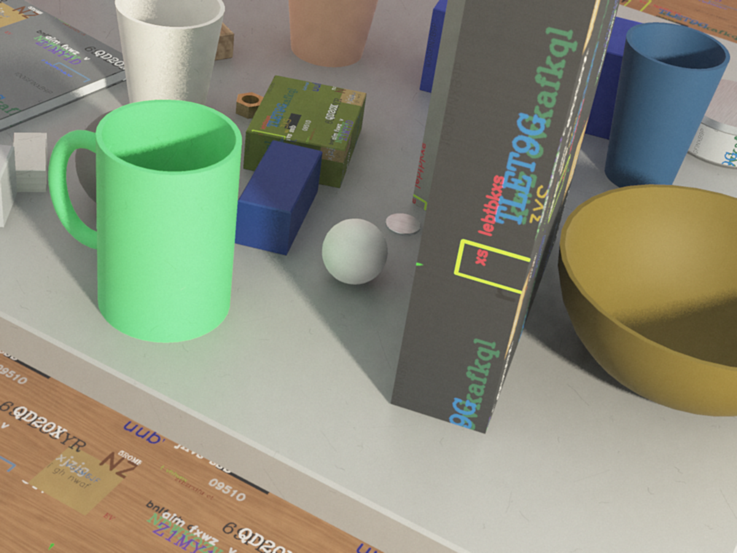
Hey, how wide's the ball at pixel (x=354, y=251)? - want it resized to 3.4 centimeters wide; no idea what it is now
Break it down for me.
Distance ~ 72.7 cm
Edge pixels: (322, 251), (387, 251)
Apparent size = 387 - 322 = 65 px
Focal length ~ 1220 px
True size = distance * apparent size / focal length = 72.7 * 65 / 1220 = 3.9 cm
